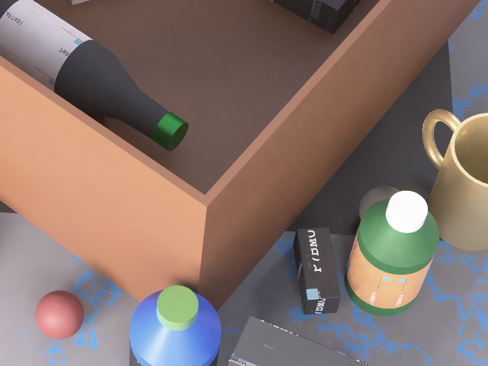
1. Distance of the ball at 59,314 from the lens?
about 110.3 cm
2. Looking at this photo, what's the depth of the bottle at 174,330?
about 99.7 cm
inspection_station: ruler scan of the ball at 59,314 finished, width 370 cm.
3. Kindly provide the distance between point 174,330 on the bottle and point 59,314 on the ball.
about 13.8 cm
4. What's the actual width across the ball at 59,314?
I think there's been a mix-up: it looks like 3.9 cm, not 370 cm.
